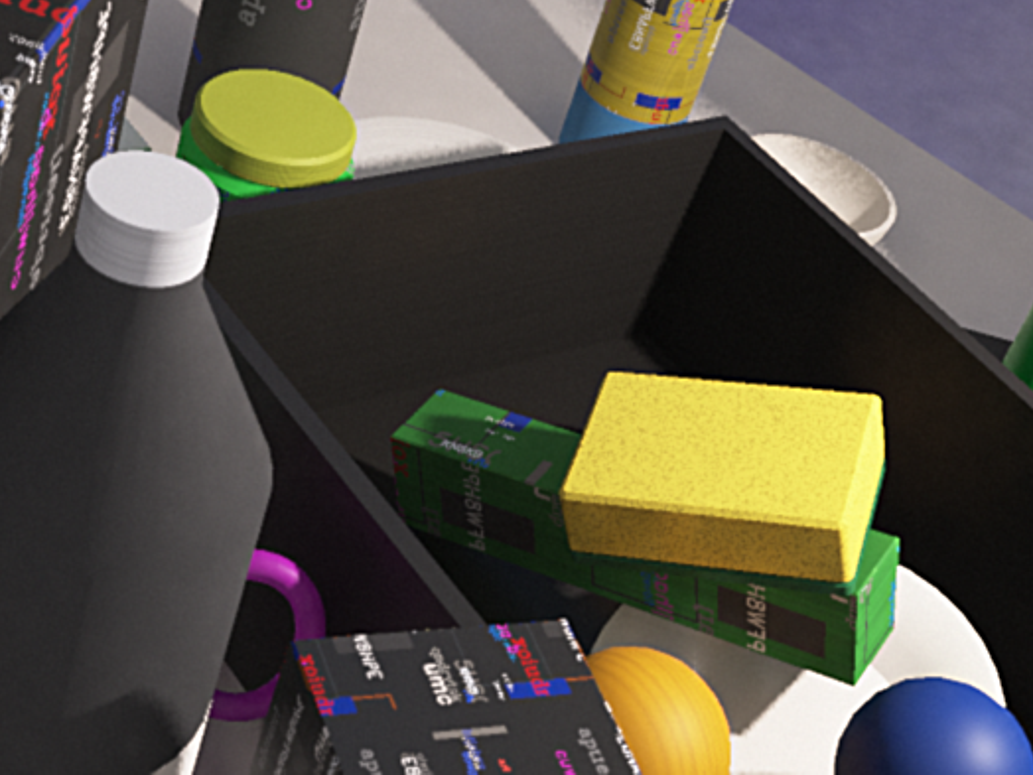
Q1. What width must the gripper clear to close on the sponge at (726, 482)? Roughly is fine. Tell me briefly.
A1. About 7cm across.

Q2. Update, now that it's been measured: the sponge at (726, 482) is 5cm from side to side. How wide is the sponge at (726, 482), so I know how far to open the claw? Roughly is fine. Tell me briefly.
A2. 5cm

